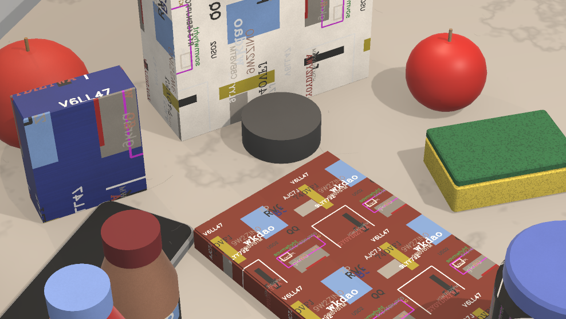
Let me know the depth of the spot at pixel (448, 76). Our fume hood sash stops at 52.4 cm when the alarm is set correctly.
approximately 79 cm
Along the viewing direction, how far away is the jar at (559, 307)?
approximately 54 cm
